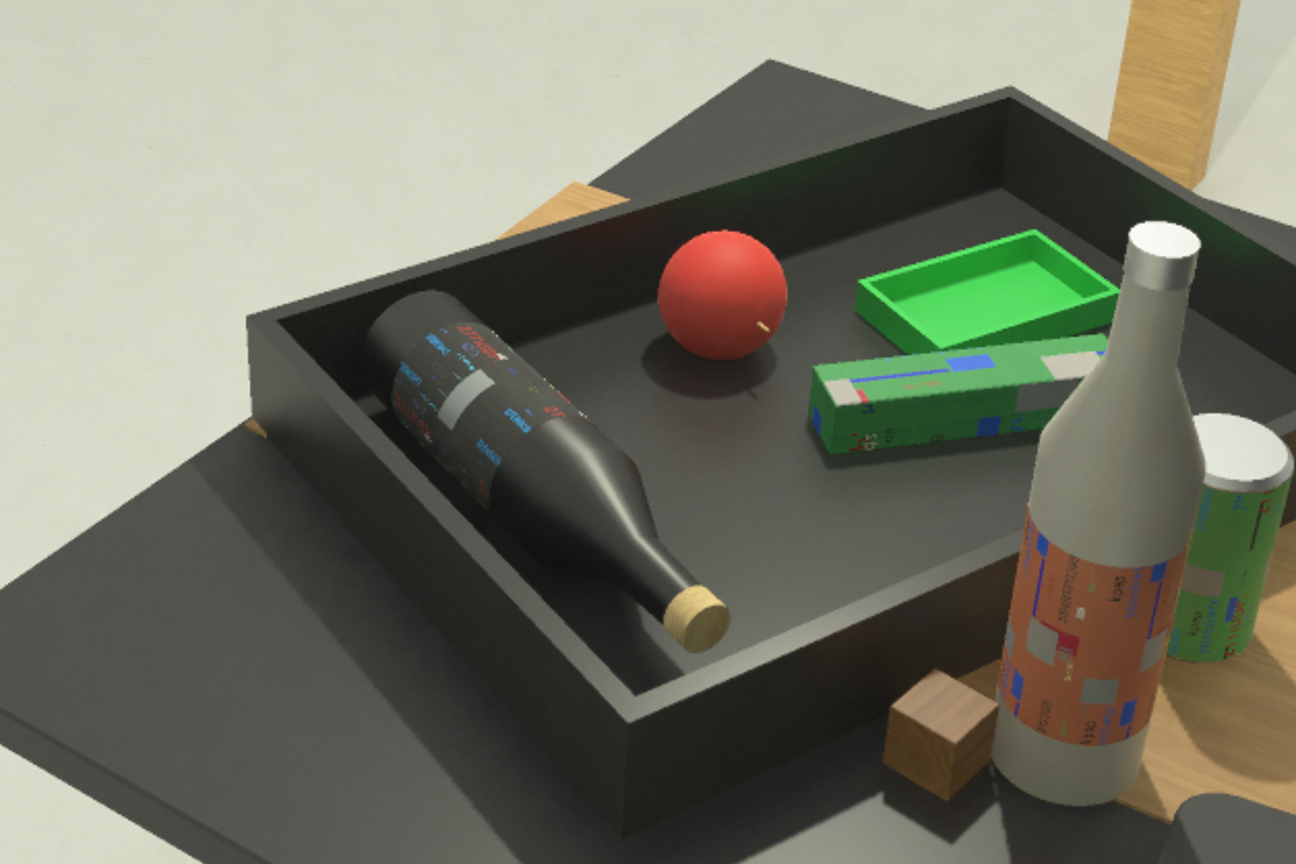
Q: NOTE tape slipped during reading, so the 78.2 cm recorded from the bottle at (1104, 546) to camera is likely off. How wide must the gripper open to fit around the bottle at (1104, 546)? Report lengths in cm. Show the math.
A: Depth ≈ 102.0 cm
Opposite edges: (1030, 496), (1191, 528)
Span in pixels = √((1191 - 1030)² + (528 - 496)²) = 164 px
Focal length ≈ 2230 px
Real span = depth × span in pixels / focal length = 102.0 × 164 / 2230 = 7.5 cm
